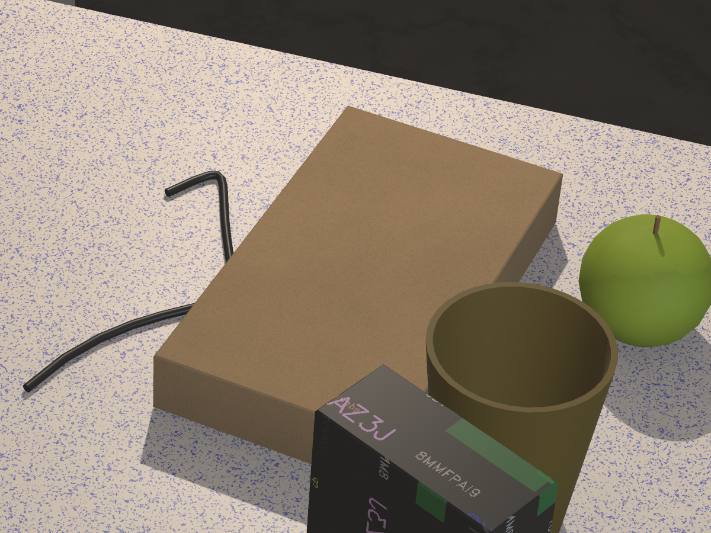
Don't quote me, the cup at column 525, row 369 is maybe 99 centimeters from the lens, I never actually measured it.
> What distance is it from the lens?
109 centimeters
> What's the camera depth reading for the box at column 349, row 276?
118 centimeters
